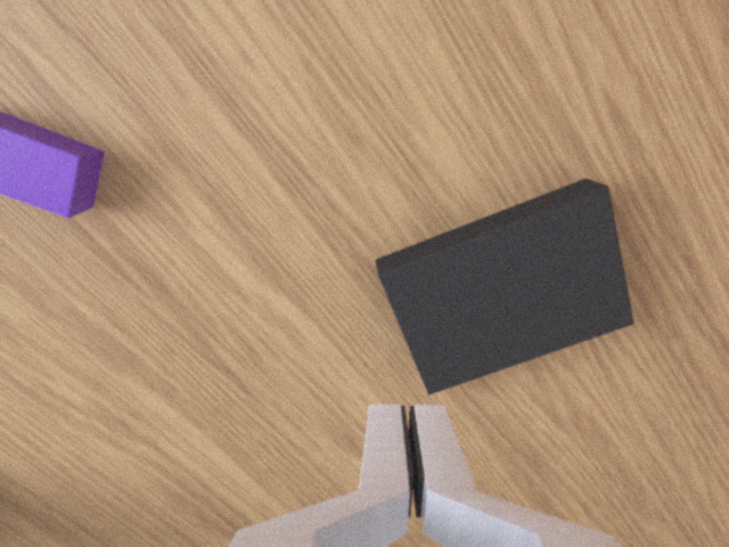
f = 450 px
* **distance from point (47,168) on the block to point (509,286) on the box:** 8 inches
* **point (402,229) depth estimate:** 9 inches
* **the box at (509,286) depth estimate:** 8 inches
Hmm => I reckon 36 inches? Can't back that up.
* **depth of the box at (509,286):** 8 inches
